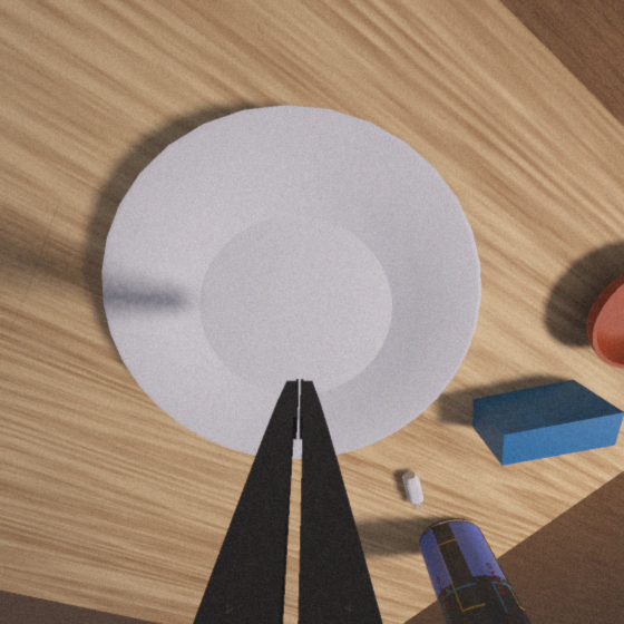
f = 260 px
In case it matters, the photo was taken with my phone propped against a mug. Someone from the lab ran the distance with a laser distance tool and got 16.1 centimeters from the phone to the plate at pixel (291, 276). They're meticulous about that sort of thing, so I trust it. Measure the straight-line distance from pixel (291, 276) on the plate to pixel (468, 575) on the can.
29.4 centimeters

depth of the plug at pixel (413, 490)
22.9 centimeters

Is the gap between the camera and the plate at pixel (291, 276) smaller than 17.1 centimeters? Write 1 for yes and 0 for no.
1

